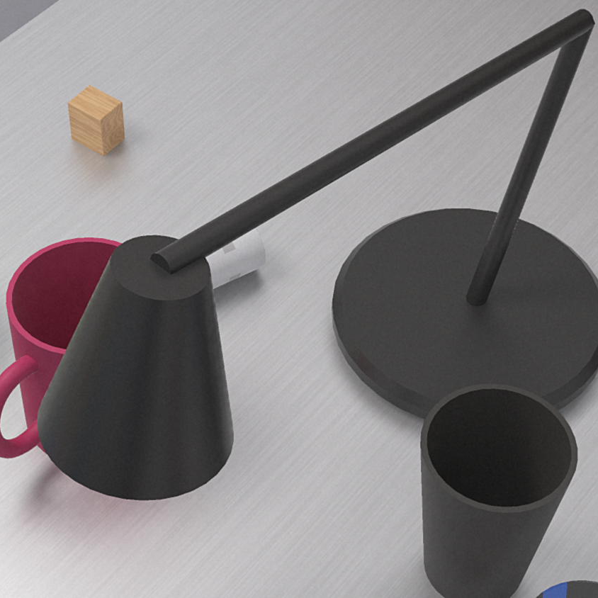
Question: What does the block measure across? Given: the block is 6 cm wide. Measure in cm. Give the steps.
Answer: Actual size = 6.0 cm, as given
There's nothing to calculate: the width is 6.0 cm.
